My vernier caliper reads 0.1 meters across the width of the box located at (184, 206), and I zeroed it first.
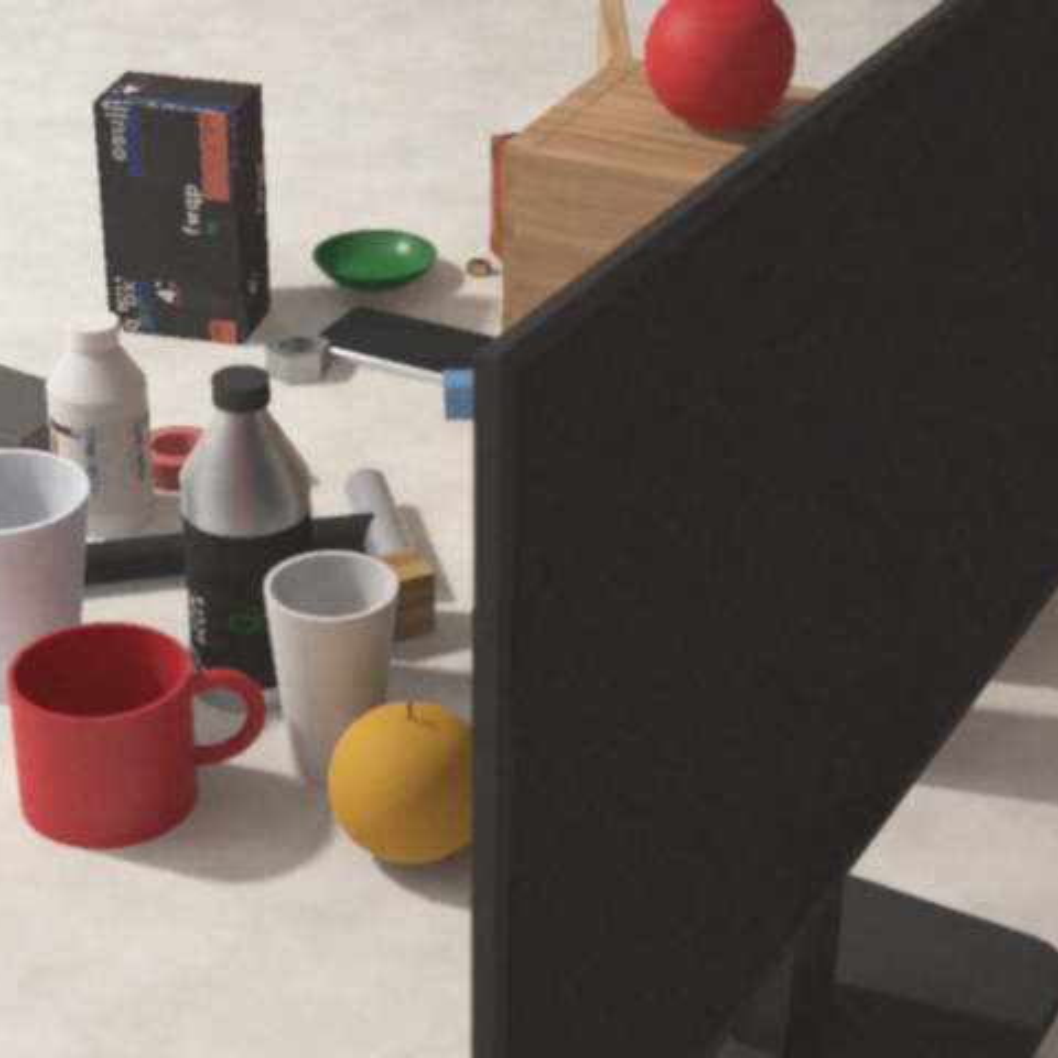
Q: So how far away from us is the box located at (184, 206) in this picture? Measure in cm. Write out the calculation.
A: Actual span ≈ 10.0 cm, as given
Edges: (101, 211), (264, 205)
Span in the image = sqrt((264 - 101)^2 + (211 - 205)^2) = 163 px
Focal length ≈ 2520 px
Depth = focal length * actual span / span in the image = 2520 * 10.0 / 163 = 154.6 cm
